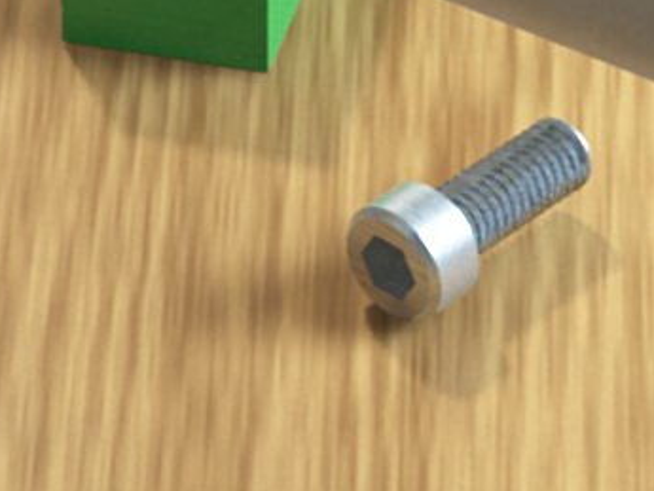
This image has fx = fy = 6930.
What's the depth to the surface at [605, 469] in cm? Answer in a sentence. Seen from the camera, the surface at [605, 469] lies at a depth of 131 cm.
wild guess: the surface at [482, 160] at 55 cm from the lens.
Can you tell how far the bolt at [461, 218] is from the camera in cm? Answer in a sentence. The bolt at [461, 218] has a depth from the camera of 133 cm.
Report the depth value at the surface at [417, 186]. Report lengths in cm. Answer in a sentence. Seen from the camera, the surface at [417, 186] lies at a depth of 134 cm.
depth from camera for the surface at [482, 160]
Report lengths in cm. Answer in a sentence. Measured from the camera, the surface at [482, 160] is 135 cm away.
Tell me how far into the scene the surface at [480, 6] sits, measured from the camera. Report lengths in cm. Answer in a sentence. The depth at the surface at [480, 6] is 101 cm.
